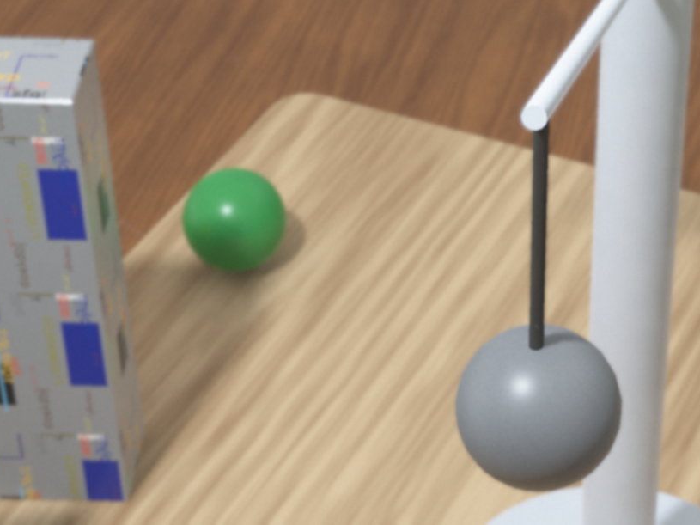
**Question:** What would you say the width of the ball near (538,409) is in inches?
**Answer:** 1.4

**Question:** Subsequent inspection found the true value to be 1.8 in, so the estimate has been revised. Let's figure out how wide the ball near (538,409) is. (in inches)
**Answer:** 1.8

